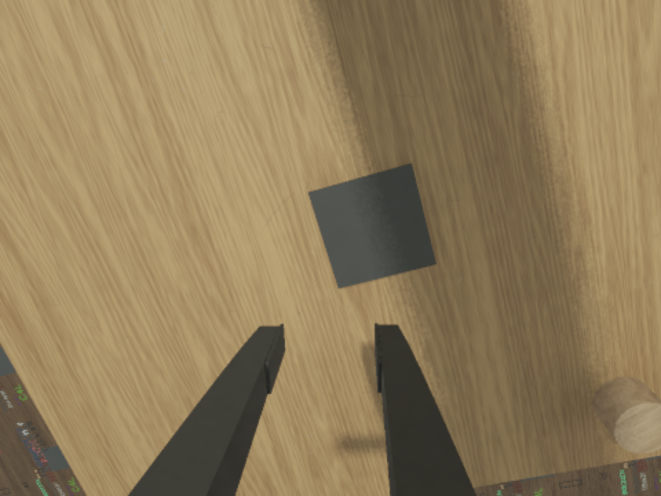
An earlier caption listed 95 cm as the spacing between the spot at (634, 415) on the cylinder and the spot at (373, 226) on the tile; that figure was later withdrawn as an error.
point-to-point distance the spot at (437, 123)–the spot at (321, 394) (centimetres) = 18.7
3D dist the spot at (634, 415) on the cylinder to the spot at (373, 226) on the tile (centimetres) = 18.7
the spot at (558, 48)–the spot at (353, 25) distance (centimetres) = 10.6
